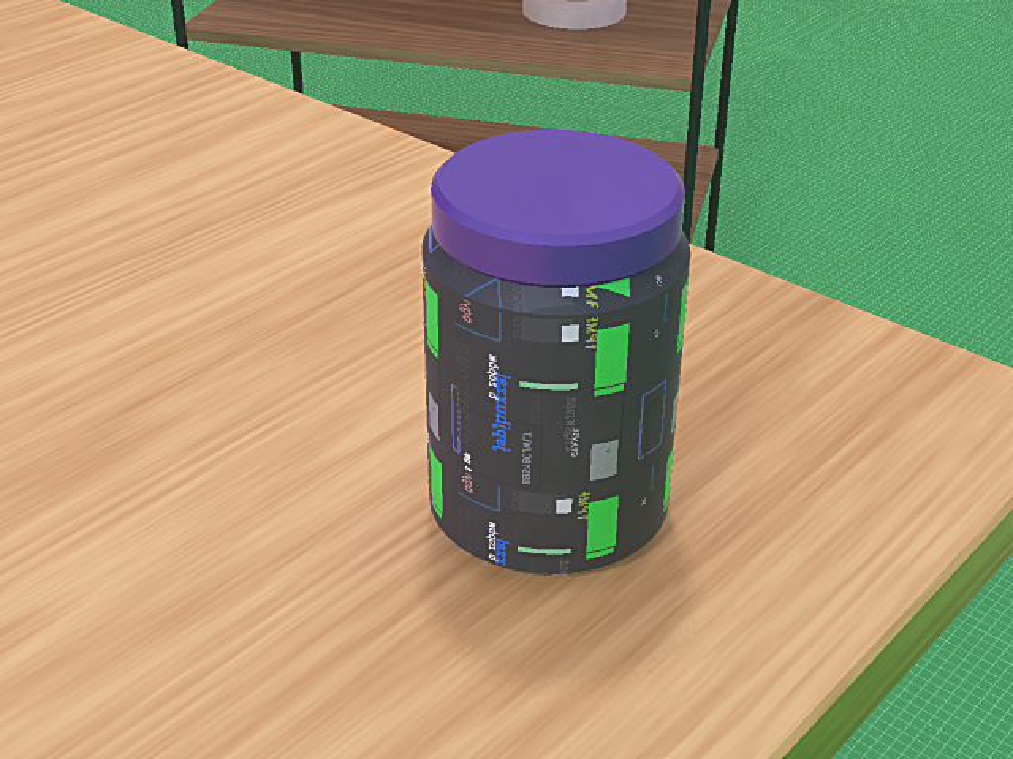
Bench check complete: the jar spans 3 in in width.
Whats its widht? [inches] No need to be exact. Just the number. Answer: 3
